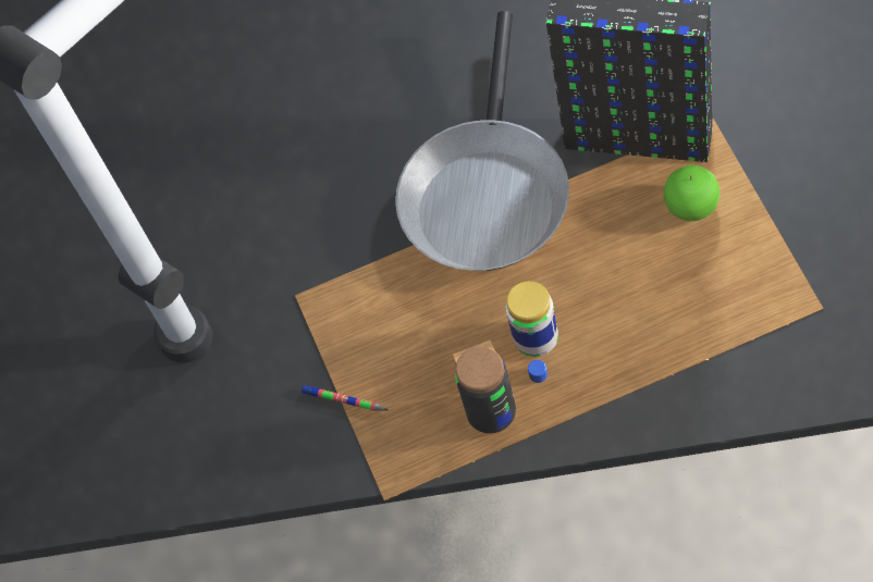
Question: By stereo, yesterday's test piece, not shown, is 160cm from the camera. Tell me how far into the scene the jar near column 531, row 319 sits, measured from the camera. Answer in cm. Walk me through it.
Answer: True size ≈ 6.1 cm
Edges: (508, 323), (554, 314)
Size in the image = √((554 − 508)² + (323 − 314)²) = 47 px
Focal length ≈ 1890 px
Distance = focal length × true size / size in the image = 1890 × 6.1 / 47 = 245.3 cm
